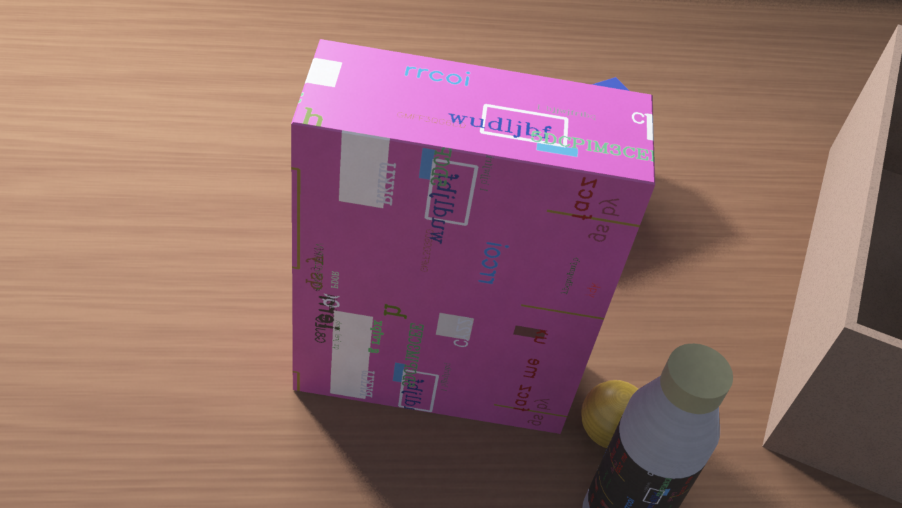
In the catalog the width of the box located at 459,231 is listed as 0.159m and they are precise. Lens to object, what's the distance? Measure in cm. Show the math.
Actual span = 15.9 cm (given)
Endpoints: (292, 212), (623, 267)
Span in the image = √((623 − 292)² + (267 − 212)²) = 336 px
Focal length ≈ 990 px
Depth = focal length × actual span ÷ span in the image = 990 × 15.9 ÷ 336 = 46.8 cm
